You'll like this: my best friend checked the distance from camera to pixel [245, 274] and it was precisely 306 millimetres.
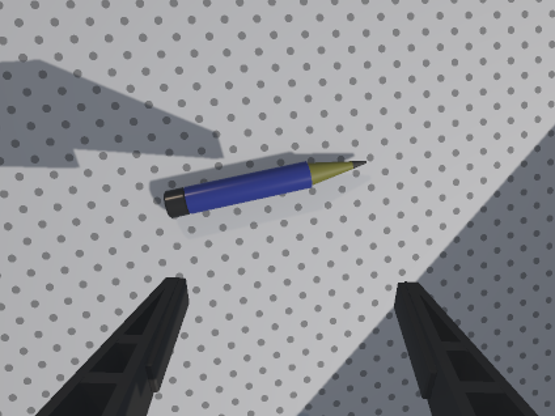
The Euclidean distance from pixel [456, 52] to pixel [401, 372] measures 259 millimetres.
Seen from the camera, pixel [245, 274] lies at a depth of 306 millimetres.
